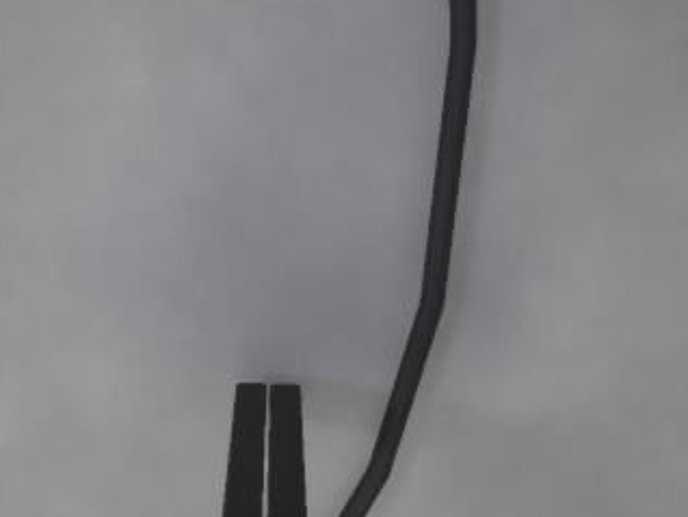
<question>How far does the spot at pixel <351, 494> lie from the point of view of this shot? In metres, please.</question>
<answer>0.186 m</answer>
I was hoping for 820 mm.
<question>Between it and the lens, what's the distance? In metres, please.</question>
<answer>0.186 m</answer>
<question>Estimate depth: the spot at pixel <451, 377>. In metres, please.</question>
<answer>0.181 m</answer>
